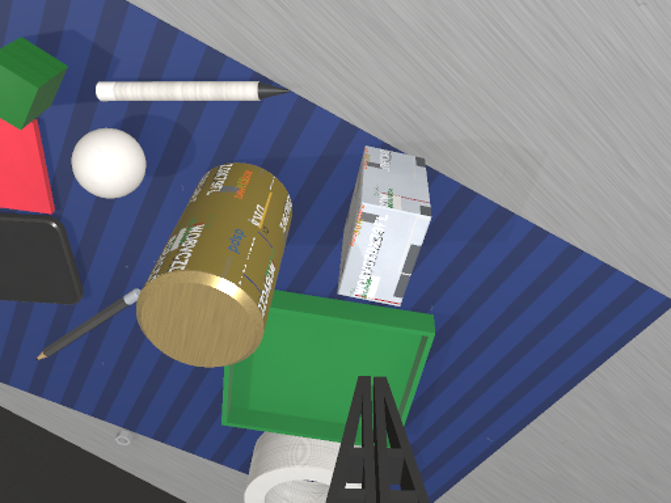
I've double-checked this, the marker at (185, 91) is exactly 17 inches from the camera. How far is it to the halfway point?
8.5 inches
